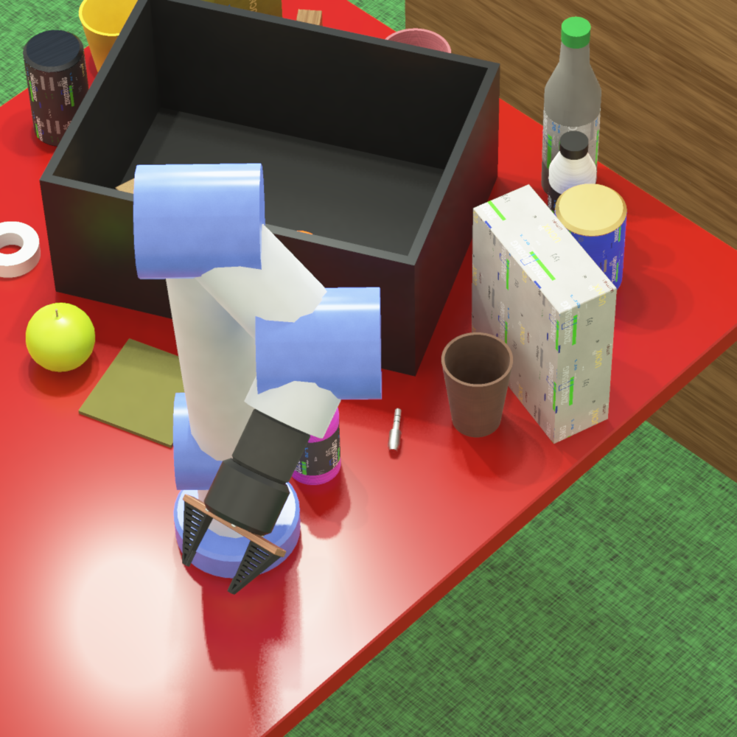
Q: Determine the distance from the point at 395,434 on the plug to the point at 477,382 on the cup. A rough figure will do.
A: around 10 cm
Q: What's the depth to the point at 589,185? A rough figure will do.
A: around 309 cm
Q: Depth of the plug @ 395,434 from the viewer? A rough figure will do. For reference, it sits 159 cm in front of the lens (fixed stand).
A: 159 cm
